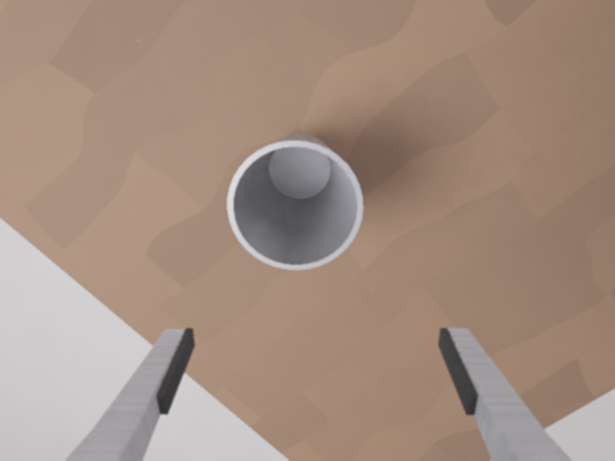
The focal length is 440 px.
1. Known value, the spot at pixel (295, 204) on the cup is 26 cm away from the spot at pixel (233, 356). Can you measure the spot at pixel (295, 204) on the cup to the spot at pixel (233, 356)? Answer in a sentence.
Measured point to point, the spot at pixel (295, 204) on the cup and the spot at pixel (233, 356) are 26 cm apart.
